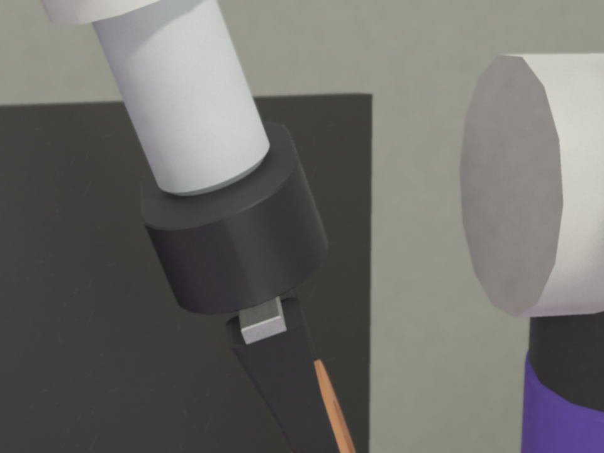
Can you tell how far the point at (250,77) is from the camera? 323cm.
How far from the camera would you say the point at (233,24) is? 319.7cm.
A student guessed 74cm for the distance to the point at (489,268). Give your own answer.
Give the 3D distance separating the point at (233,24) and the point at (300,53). 18.1cm.
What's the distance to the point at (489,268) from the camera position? 45.4cm.
